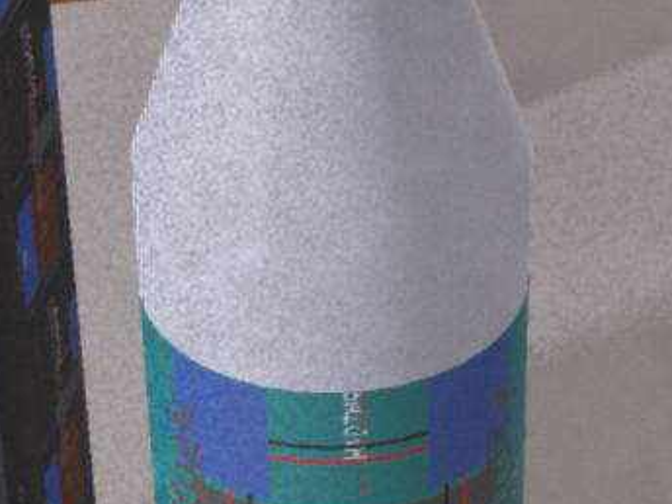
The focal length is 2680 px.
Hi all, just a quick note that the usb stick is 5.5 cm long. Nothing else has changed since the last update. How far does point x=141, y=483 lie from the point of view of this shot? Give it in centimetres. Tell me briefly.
Roughly 55.2 cm from the viewpoint.

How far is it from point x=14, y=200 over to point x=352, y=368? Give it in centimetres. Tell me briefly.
Close to 7.3 cm.

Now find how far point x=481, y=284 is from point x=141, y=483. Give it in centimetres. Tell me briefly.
About 17.9 cm apart.

